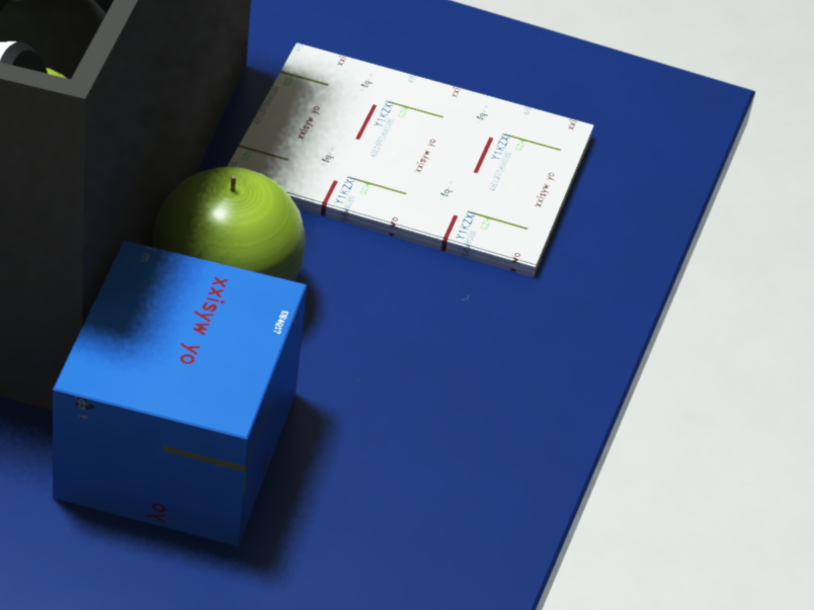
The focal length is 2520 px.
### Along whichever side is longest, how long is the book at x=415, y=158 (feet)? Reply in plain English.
It measures roughly 0.6 ft.

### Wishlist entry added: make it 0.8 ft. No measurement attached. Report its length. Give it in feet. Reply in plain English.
It comes to about 0.6 ft.

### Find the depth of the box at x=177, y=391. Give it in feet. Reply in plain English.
Close to 4 ft.

